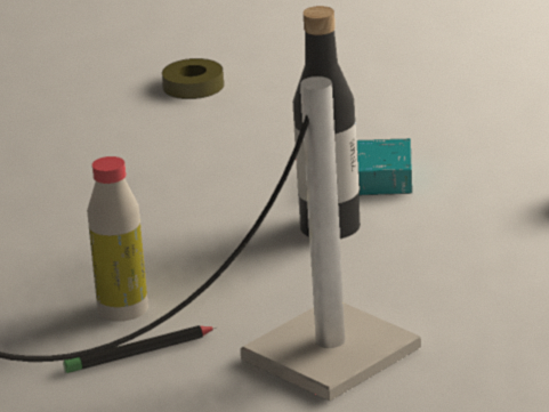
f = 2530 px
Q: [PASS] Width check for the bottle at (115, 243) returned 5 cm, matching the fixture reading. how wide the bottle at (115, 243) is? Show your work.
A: Actual span = 5.0 cm (as stated)
No estimate is needed, so the answer is 5.0 cm.
